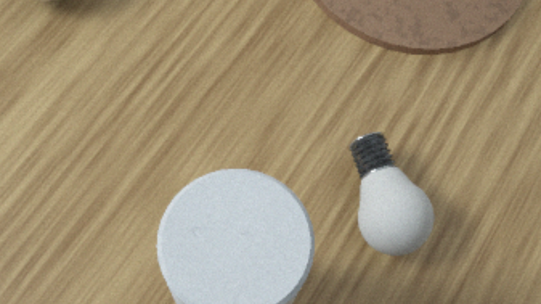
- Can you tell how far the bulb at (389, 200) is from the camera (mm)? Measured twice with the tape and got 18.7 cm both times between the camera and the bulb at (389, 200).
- 187 mm
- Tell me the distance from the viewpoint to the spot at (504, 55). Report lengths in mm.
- 232 mm
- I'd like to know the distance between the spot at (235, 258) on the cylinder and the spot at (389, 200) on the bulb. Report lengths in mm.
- 78 mm
